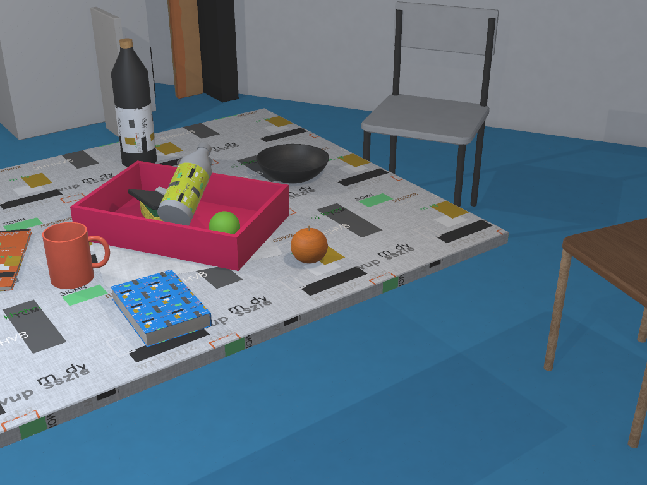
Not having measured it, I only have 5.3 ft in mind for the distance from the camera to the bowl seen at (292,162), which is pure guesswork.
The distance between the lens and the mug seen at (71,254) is 5 ft.
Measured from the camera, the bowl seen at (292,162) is 6.8 ft away.
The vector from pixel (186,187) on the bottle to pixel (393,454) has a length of 3.4 ft.
